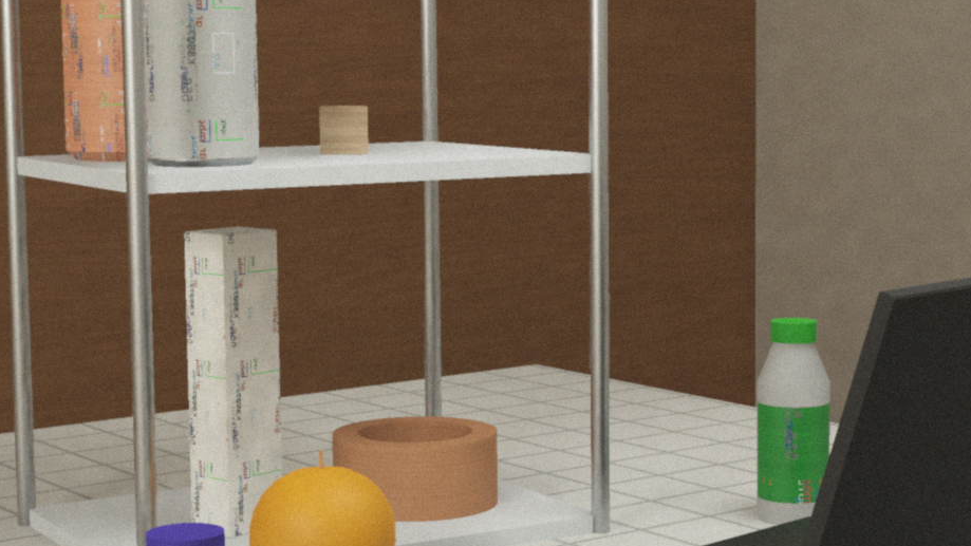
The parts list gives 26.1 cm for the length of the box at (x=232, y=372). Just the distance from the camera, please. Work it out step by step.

Real size ≈ 26.1 cm (given)
Endpoints: (230, 227), (237, 535)
Size in the image = √((237 − 230)² + (535 − 227)²) = 308 px
Focal length ≈ 2040 px
Distance = focal length × real size / size in the image = 2040 × 26.1 / 308 = 172.9 cm
